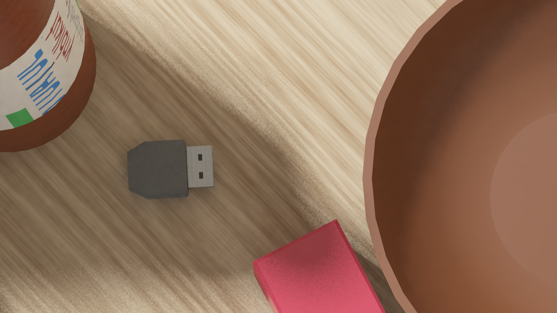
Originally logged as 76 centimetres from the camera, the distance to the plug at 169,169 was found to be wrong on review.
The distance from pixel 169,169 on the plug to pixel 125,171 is 1.8 centimetres.
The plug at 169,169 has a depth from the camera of 64.7 centimetres.
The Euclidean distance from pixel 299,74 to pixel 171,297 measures 8.8 centimetres.
